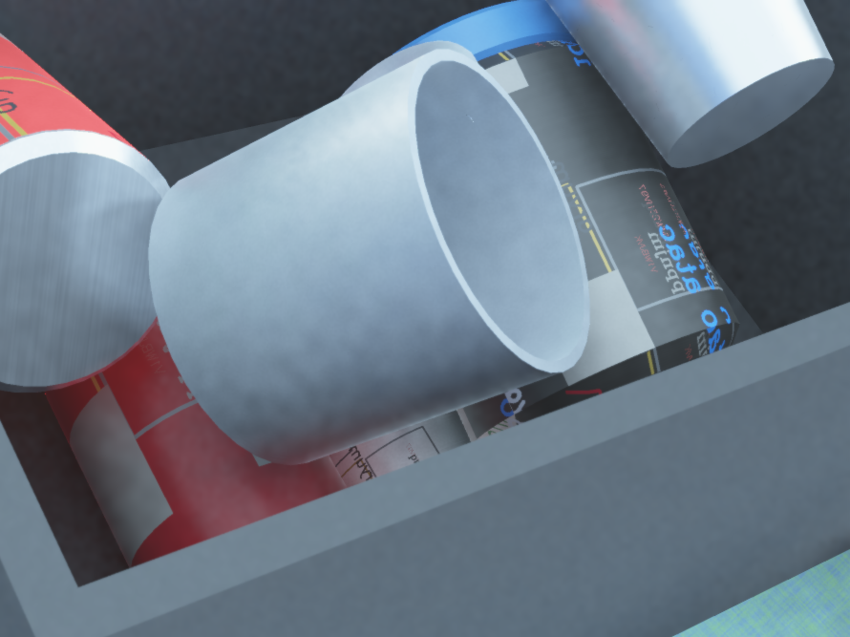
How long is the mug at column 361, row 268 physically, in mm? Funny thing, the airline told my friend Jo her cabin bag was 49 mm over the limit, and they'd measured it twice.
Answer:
115 mm
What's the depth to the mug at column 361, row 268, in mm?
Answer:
320 mm
